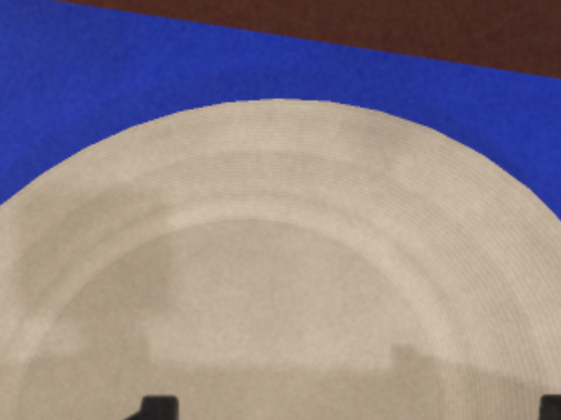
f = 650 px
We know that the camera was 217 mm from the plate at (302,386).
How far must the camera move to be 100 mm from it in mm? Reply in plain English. That comes to 117 mm.
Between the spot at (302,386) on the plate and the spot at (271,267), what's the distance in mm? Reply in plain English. In the real scene, the spot at (302,386) on the plate and the spot at (271,267) are separated by 50 mm, point to point.
